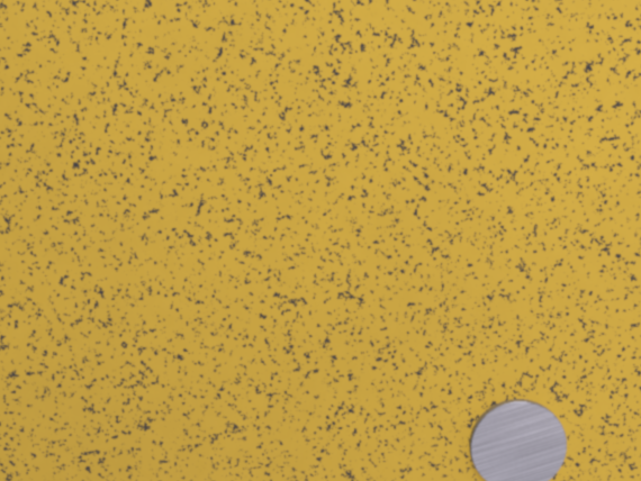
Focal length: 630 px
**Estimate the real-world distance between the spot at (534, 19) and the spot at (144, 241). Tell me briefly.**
Just about 4.1 in.

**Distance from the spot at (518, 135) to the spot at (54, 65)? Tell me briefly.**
Straight line: 4.3 in.

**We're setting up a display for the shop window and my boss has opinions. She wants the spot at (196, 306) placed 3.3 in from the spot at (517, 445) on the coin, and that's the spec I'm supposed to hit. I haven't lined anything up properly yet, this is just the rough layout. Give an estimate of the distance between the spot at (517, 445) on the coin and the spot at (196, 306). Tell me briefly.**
About 3.4 in, straight-line.

